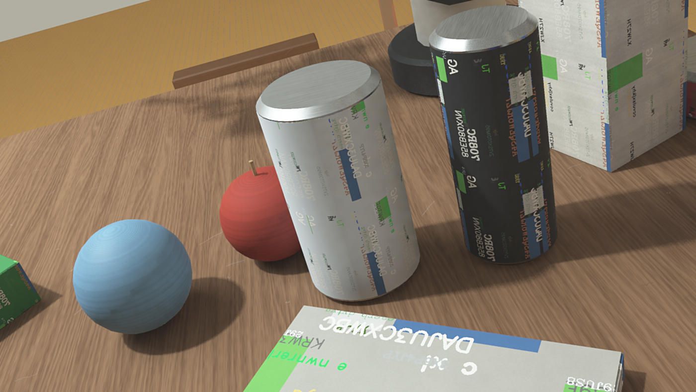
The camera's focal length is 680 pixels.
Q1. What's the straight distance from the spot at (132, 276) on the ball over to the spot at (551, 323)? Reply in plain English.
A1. From the spot at (132, 276) on the ball to the spot at (551, 323) it is 0.221 meters.

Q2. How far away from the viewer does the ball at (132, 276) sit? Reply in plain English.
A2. The camera sees the ball at (132, 276) at a depth of 0.371 meters.

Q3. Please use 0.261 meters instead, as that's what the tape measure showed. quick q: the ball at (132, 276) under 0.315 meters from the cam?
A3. Yes

